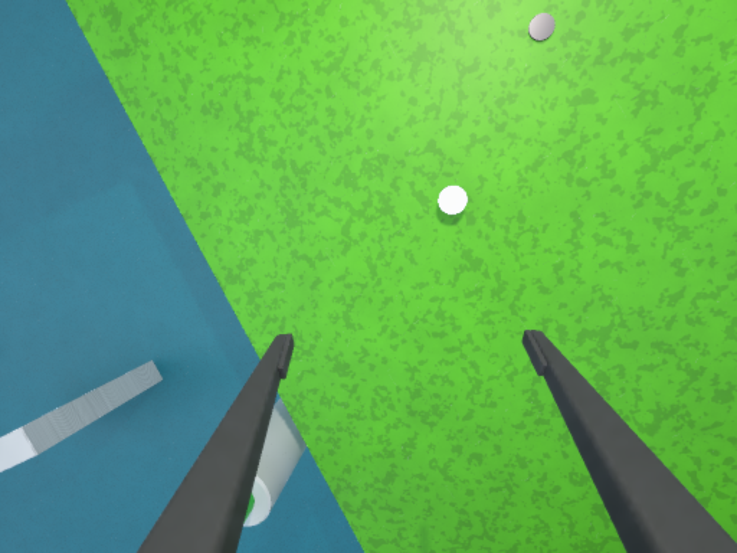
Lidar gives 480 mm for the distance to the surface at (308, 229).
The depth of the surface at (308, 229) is 480 mm.
